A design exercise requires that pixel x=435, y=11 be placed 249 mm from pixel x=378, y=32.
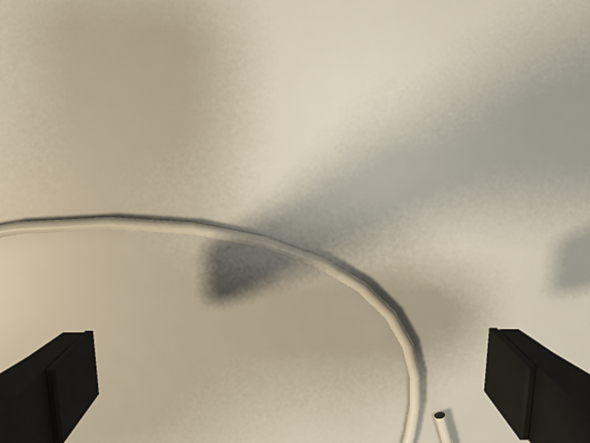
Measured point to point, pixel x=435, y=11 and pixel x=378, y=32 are 16 mm apart.
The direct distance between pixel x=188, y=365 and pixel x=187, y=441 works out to 25 mm.
